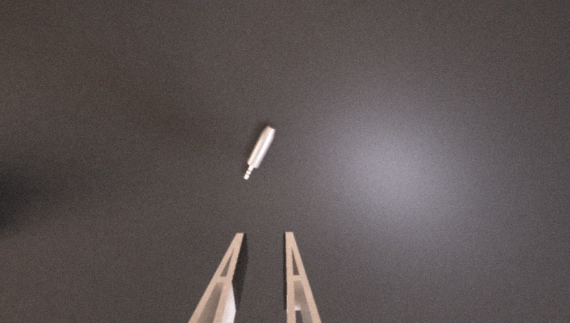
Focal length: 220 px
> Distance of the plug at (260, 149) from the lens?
163 mm
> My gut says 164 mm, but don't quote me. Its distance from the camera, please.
163 mm
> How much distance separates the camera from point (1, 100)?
162 mm
